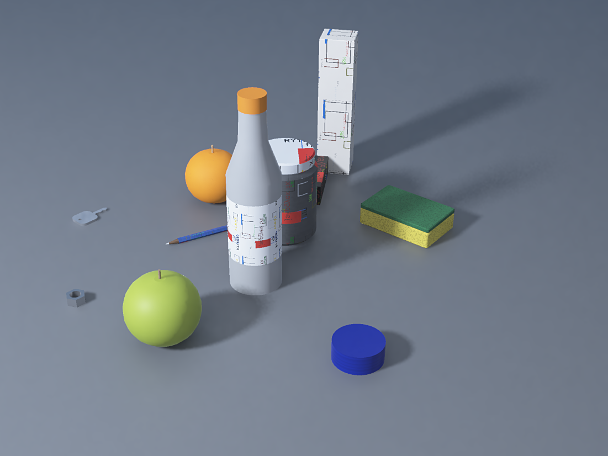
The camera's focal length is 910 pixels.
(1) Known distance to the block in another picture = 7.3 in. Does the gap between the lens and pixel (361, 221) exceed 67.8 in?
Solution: No.
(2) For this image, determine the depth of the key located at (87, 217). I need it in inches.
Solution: 45.3 in.
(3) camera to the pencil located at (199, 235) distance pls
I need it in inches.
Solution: 43.8 in.
